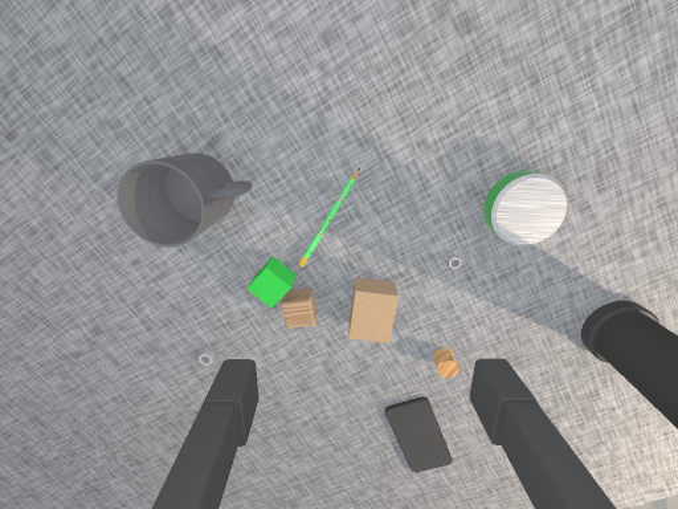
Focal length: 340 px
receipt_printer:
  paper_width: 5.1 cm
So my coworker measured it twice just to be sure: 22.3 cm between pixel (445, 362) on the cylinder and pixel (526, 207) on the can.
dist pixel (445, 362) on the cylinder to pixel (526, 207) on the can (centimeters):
22.3
